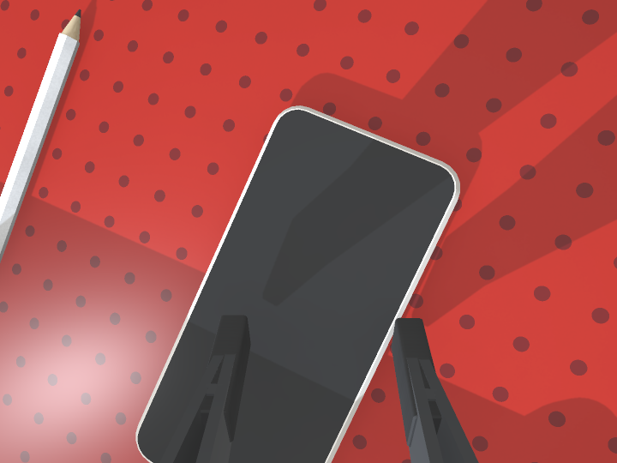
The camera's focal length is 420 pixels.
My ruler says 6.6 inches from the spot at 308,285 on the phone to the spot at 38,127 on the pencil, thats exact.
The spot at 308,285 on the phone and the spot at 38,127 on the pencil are 6.6 inches apart.
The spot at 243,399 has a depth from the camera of 7.5 inches.
